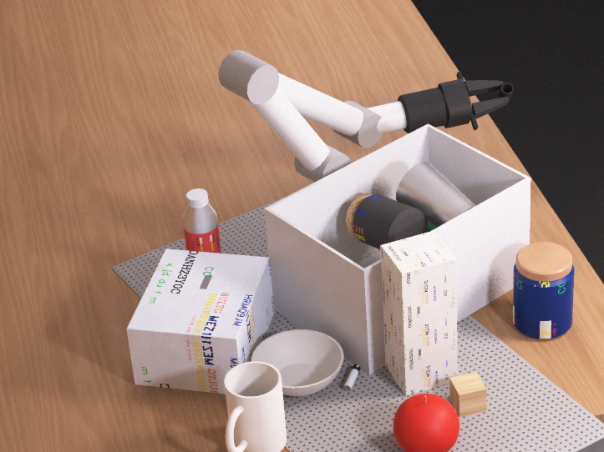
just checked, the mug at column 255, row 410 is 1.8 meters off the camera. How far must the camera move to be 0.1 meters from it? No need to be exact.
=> 1.7 meters
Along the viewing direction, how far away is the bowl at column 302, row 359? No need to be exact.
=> About 2 meters
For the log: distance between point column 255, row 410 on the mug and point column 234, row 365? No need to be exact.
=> About 0.1 meters
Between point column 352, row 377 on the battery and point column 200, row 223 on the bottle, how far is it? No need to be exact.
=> About 0.3 meters
